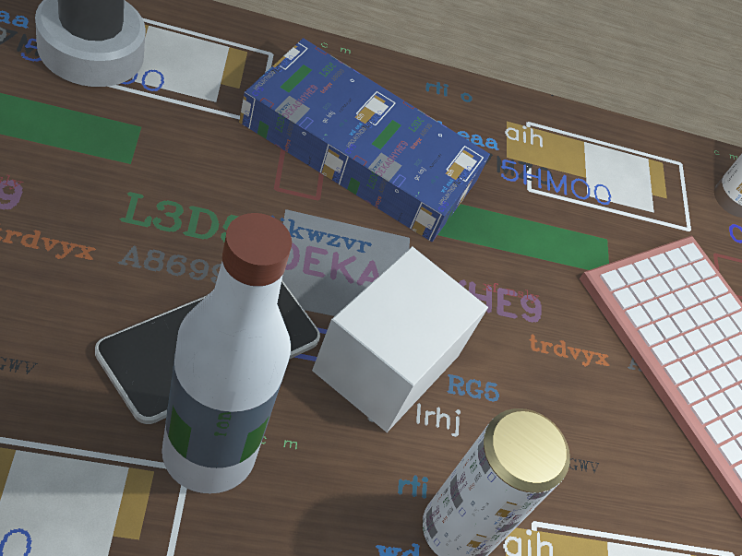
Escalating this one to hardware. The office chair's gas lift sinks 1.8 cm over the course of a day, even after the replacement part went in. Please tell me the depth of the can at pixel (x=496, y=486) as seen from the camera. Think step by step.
Actual size ≈ 5.1 cm
Endpoints: (463, 458), (525, 518)
Size in pixels = √((525 - 463)² + (518 - 458)²) = 86 px
Focal length ≈ 950 px
Depth = focal length · actual size / size in pixels = 950 · 5.1 / 86 = 56.3 cm
